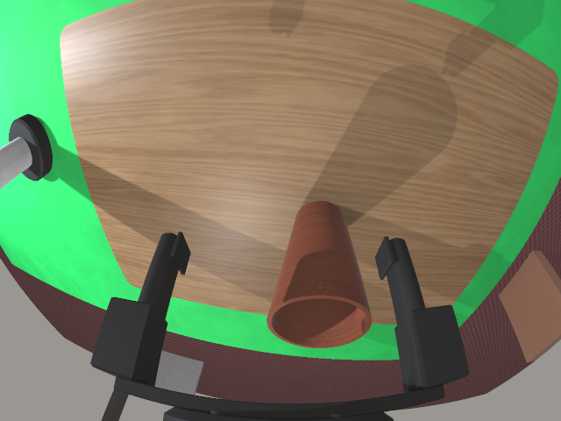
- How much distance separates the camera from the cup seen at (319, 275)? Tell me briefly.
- Maybe 14.4 cm.
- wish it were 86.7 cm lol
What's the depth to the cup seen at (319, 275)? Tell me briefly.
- Depth: 14.4 cm.
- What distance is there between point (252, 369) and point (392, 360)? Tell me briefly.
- Approximately 140.4 cm.
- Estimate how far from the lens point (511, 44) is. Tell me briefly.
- About 11.8 cm.
